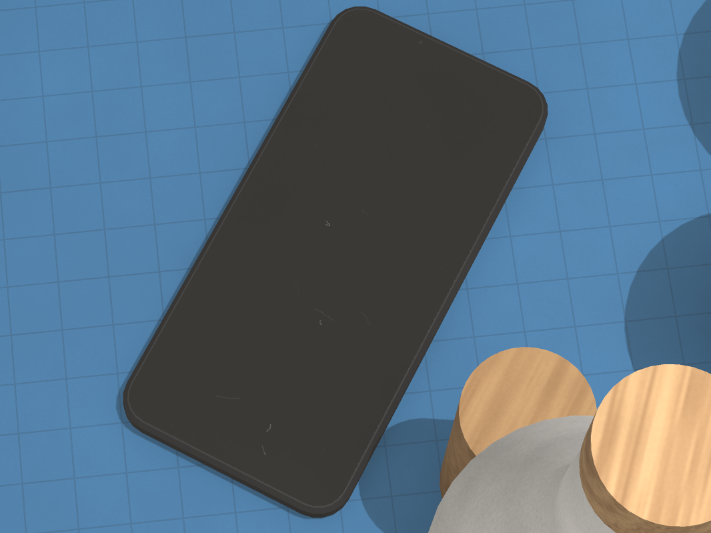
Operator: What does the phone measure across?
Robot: I'd put it at 7.7 cm.
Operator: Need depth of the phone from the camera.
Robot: About 75 cm from the camera.
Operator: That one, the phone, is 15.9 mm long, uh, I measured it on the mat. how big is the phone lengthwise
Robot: Roughly 15.9 cm. The 15.9 mm figure must have the wrong number or unit.
